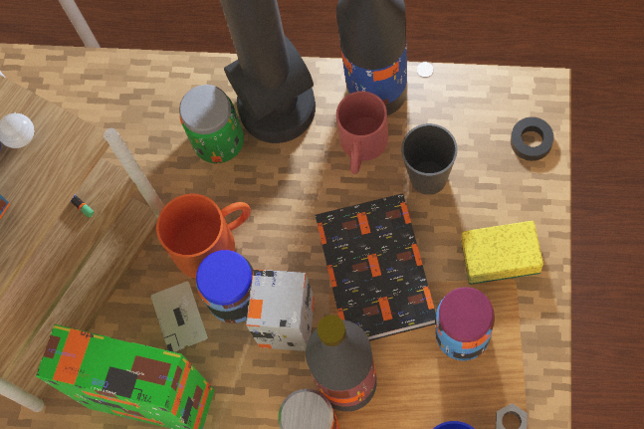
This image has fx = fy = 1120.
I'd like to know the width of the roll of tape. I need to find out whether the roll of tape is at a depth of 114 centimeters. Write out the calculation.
Depth ≈ 157.1 cm
Edge pixels: (512, 134), (551, 143)
Size in the image = sqrt((551 - 512)^2 + (143 - 134)^2) = 40 px
Actual size = depth * size in the image / focal length = 157.1 * 40 / 1120 = 5.6 cm
